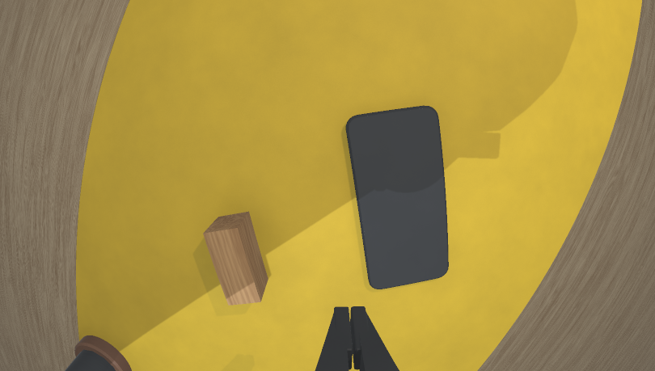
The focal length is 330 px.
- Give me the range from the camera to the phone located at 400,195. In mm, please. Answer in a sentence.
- It's 267 mm away.
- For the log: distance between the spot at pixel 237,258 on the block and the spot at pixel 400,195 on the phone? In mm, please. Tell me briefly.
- About 143 mm apart.
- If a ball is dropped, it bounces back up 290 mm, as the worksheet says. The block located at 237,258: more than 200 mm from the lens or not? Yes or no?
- yes
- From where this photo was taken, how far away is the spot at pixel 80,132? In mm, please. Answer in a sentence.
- The camera is 1085 mm from the spot at pixel 80,132.
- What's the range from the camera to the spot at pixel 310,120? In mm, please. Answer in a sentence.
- It's 260 mm away.
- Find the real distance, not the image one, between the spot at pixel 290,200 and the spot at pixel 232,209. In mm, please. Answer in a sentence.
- It comes to 53 mm.
